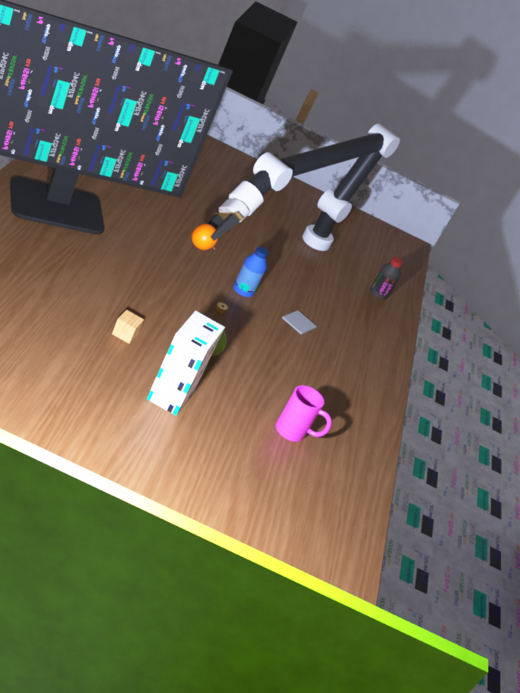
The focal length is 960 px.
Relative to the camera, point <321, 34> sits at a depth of 545 cm.
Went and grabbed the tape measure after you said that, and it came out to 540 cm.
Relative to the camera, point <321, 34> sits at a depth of 540 cm.
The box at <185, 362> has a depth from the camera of 181 cm.
